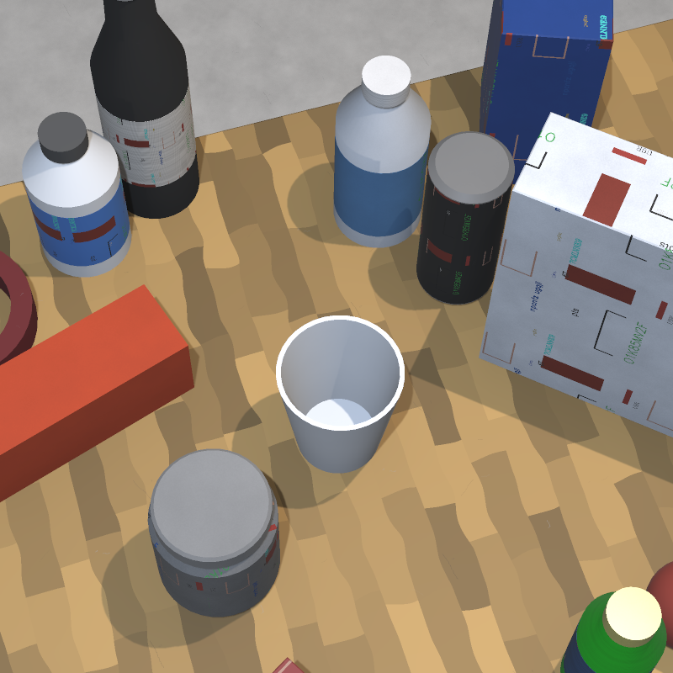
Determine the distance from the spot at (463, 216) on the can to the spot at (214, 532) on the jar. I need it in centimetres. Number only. 24.8
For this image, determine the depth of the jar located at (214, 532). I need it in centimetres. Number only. 92.2
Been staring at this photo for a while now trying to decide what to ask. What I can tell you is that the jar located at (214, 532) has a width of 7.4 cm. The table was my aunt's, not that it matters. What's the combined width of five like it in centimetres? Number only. 37
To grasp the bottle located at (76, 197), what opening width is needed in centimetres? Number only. 5.9
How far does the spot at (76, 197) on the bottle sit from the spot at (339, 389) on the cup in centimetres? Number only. 20.7
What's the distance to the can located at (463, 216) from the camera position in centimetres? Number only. 100
